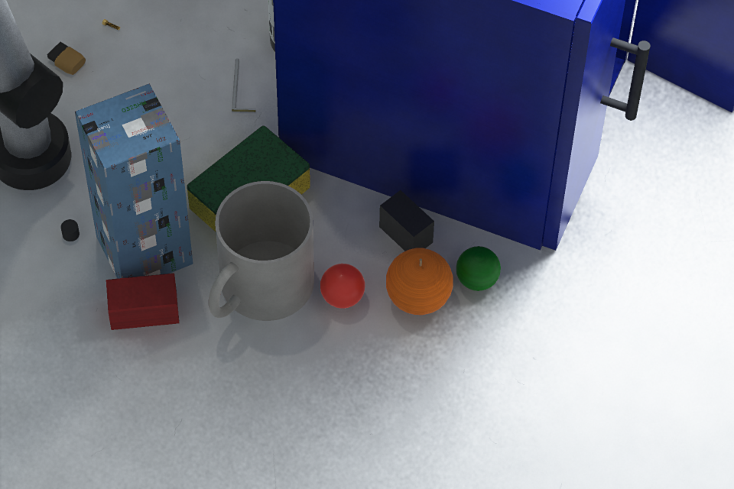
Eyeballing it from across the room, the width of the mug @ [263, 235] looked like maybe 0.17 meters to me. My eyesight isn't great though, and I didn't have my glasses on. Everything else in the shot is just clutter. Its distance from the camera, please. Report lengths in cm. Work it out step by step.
True span ≈ 9.1 cm
Edge pixels: (217, 247), (313, 254)
Span in pixels = √((313 - 217)² + (254 - 247)²) = 96 px
Focal length ≈ 2220 px
Depth = focal length · true span / span in pixels = 2220 · 9.1 / 96 = 210.4 cm
